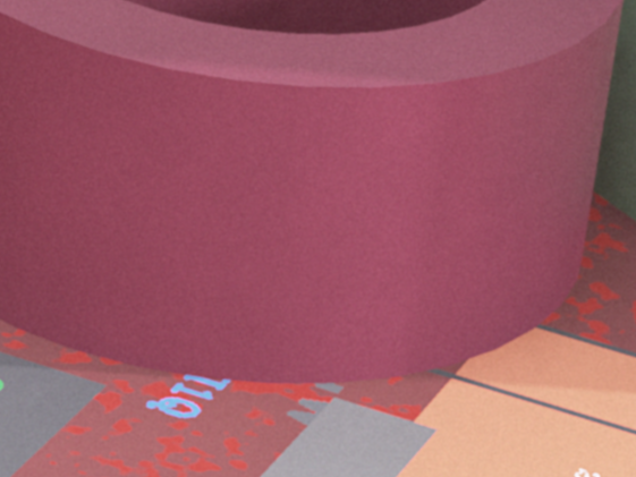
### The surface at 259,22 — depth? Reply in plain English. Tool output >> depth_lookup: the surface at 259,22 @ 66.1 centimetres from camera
It's 66.1 centimetres away.

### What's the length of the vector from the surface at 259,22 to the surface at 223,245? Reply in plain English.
Straight line: 9.4 centimetres.

